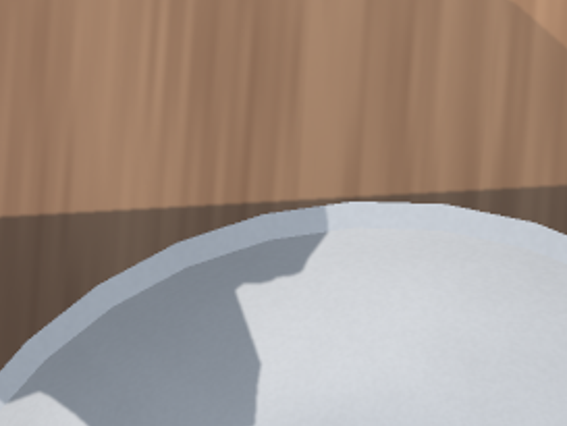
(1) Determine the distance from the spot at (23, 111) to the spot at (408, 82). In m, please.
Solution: 0.055
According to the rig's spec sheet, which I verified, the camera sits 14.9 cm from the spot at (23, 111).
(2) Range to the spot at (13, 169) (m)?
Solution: 0.149
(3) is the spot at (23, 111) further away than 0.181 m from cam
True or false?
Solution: false
